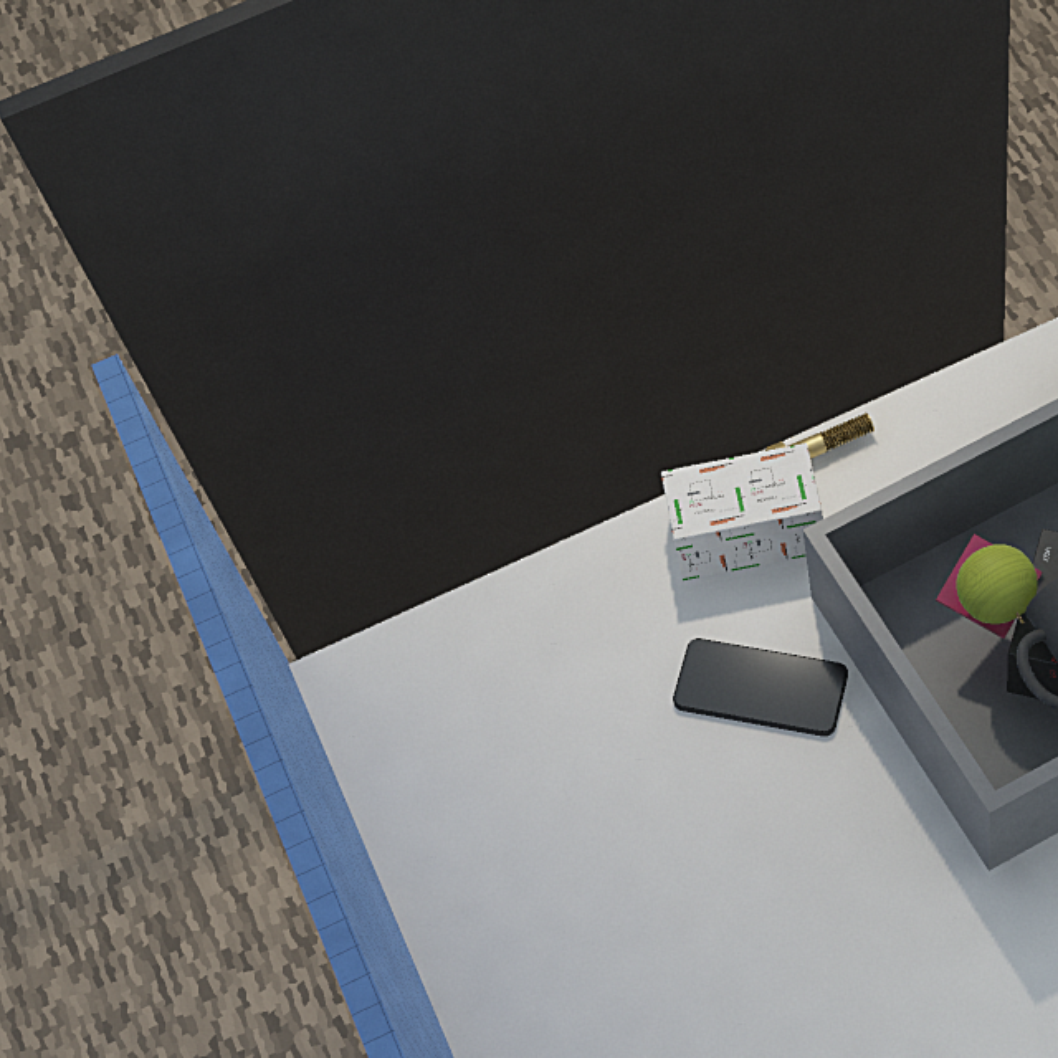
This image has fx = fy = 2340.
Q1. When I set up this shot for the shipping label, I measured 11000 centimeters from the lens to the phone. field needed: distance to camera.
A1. That 11000 centimeters doesn't fit this picture. I'd estimate 203 centimeters.

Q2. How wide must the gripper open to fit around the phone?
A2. 7 centimeters.

